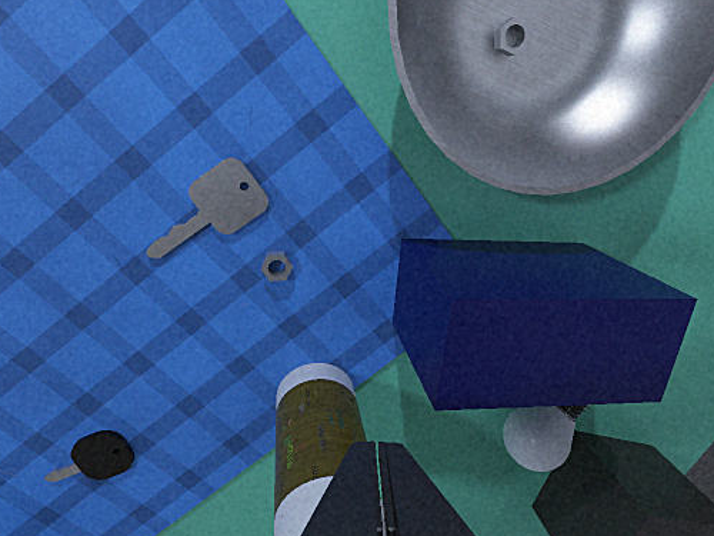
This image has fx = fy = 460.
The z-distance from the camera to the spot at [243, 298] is 22.5 cm.
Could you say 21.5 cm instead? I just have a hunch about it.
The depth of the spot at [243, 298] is 22.5 cm.
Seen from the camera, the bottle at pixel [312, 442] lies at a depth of 18.9 cm.
